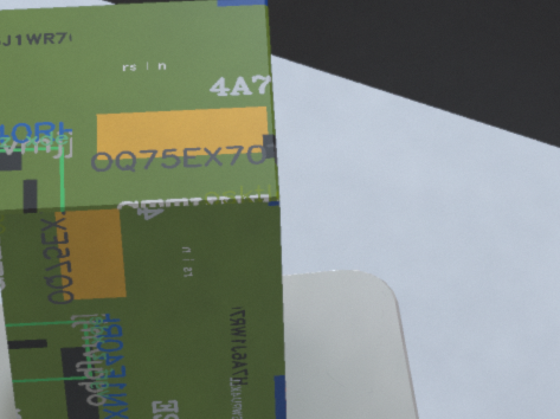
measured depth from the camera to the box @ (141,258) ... 83.1 cm
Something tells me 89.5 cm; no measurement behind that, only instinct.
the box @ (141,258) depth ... 83.1 cm
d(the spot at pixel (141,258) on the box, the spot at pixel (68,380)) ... 5 cm
